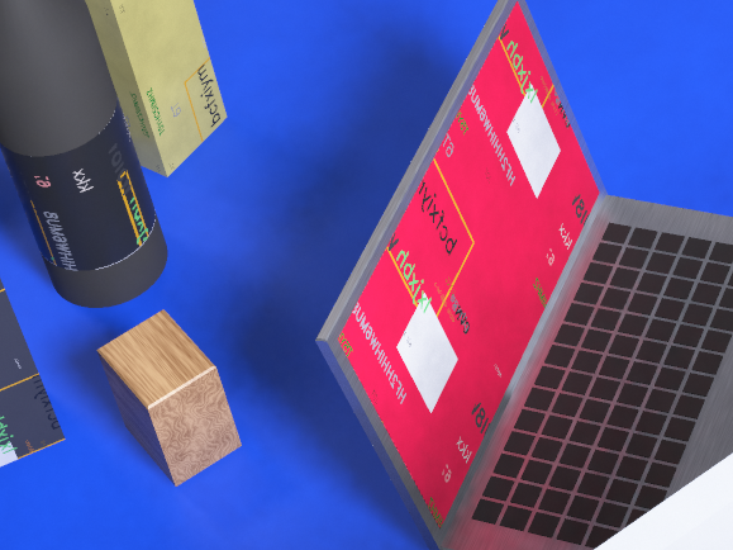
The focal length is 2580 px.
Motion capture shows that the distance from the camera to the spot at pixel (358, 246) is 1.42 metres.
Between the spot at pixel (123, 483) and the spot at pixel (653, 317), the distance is 0.29 metres.
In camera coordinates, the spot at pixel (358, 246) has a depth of 1.42 metres.
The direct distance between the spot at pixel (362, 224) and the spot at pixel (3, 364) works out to 0.23 metres.
